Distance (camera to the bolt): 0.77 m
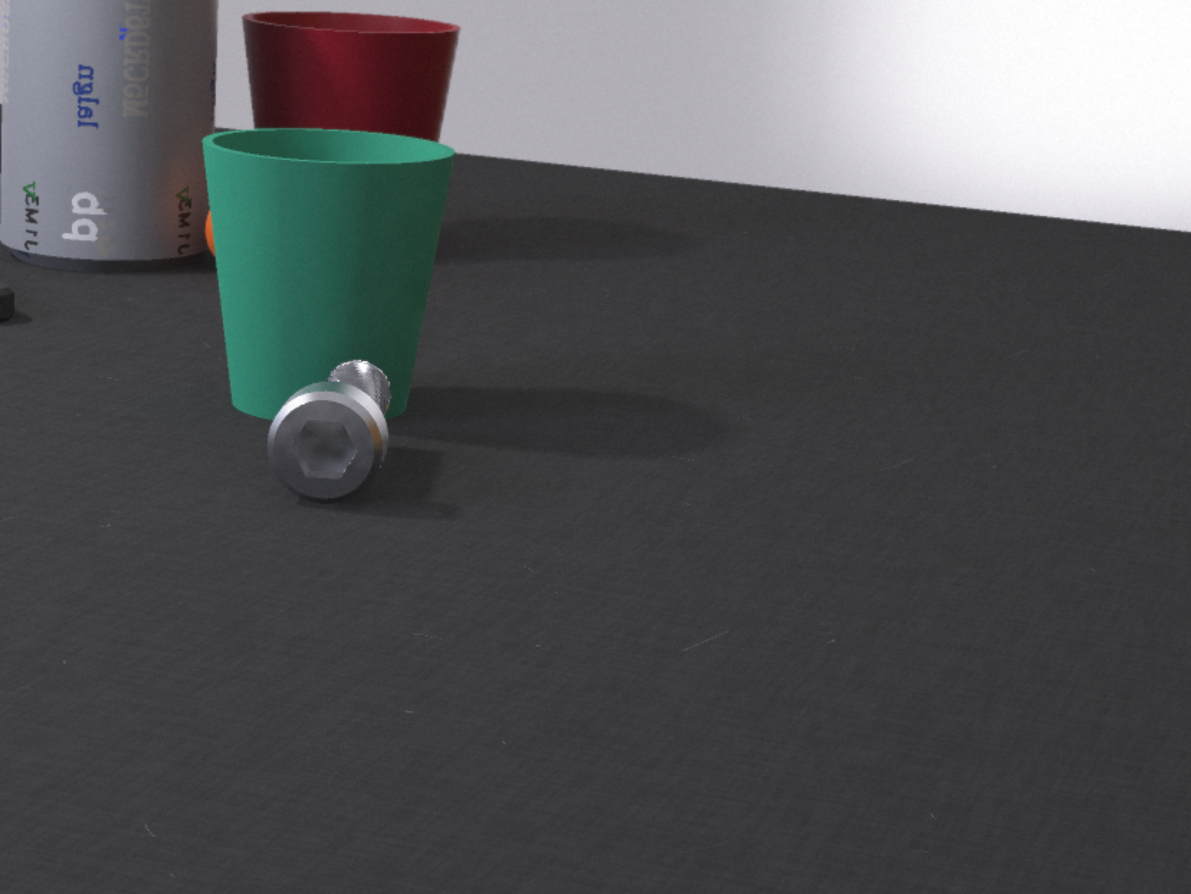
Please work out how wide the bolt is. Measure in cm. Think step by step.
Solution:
Distance ≈ 77.0 cm (from the question)
Edges: (271, 427), (387, 434)
Size in the image = √((387 − 271)² + (434 − 427)²) = 116 px
Focal length ≈ 2650 px
Real size = distance × size in the image ÷ focal length = 77.0 × 116 ÷ 2650 = 3.4 cm
